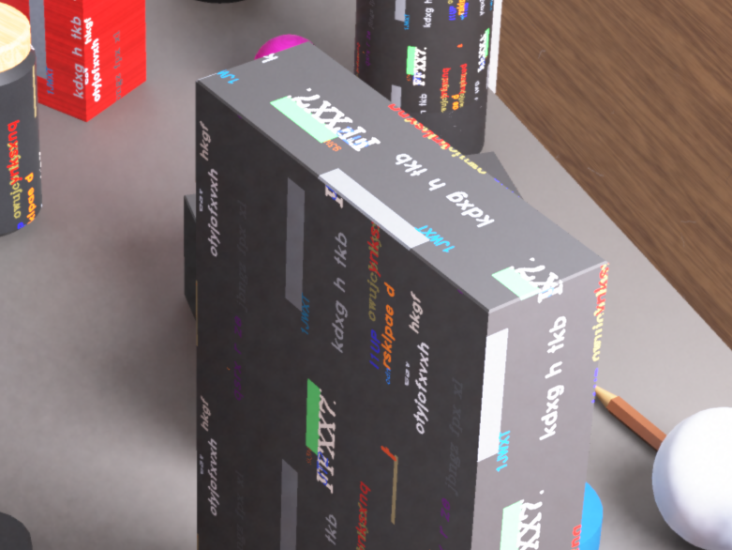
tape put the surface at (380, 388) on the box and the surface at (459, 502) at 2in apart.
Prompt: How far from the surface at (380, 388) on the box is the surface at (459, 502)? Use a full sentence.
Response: In the real scene, the surface at (380, 388) on the box and the surface at (459, 502) are separated by 2in, point to point.

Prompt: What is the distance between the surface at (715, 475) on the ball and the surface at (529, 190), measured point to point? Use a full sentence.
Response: The surface at (715, 475) on the ball and the surface at (529, 190) are 12in apart.

